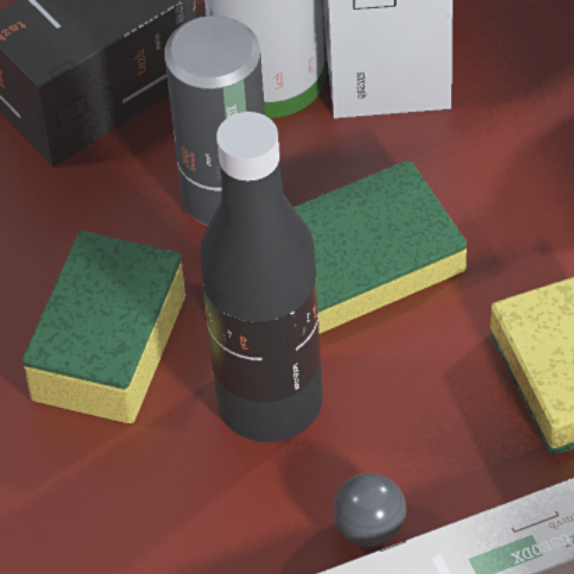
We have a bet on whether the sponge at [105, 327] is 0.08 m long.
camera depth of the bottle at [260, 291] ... 1.39 m
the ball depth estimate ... 1.44 m
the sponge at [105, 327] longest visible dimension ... 0.1 m
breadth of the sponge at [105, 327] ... 0.07 m
